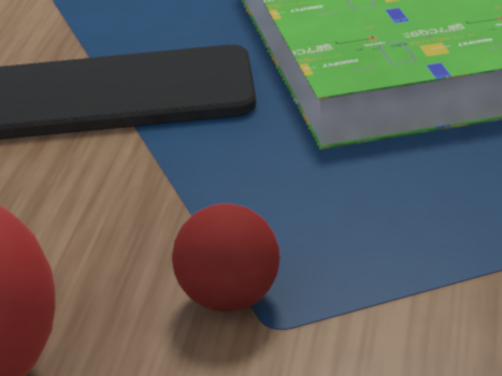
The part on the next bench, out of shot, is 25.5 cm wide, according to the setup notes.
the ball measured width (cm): 4.1
